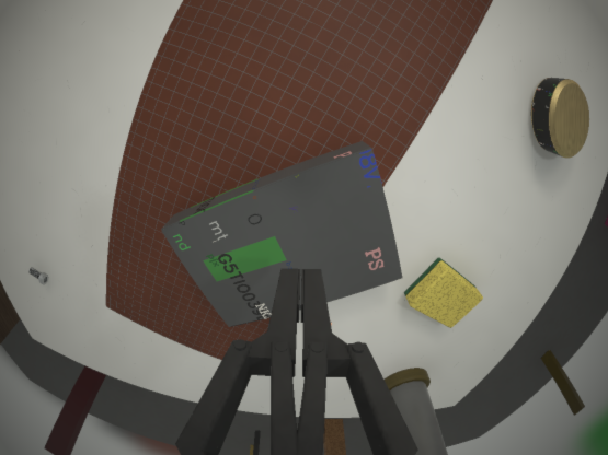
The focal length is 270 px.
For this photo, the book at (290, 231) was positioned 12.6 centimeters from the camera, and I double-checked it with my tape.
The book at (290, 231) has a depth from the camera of 12.6 centimeters.
